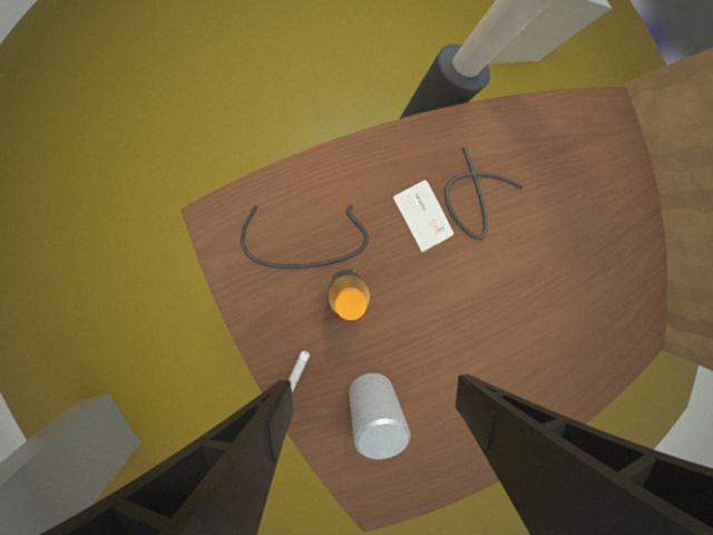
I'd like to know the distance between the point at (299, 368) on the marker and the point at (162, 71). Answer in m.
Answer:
1.776
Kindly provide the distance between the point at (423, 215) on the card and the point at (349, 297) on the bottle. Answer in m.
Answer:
0.177
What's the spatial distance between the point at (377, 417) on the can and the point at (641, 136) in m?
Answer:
0.84
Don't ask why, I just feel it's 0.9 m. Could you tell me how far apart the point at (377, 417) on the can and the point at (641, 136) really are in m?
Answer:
0.84
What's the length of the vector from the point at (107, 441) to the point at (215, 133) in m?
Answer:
1.964
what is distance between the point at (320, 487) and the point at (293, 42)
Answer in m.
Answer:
2.624
